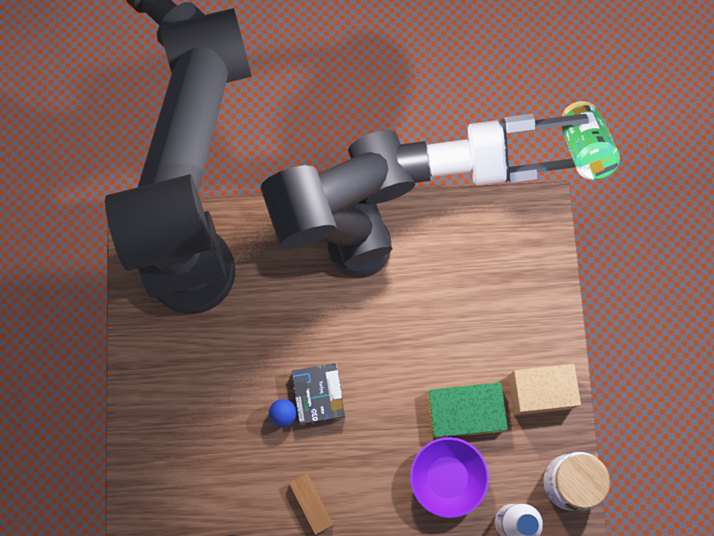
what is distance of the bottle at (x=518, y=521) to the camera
It's roughly 1.38m from the lens.
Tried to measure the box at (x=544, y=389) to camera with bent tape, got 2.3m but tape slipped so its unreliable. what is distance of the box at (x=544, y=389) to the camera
Approximately 1.5m.
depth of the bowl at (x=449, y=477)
1.53m from the camera.
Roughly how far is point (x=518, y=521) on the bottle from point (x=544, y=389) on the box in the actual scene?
Close to 0.21m.
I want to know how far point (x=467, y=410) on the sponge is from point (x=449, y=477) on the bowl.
It comes to 0.11m.
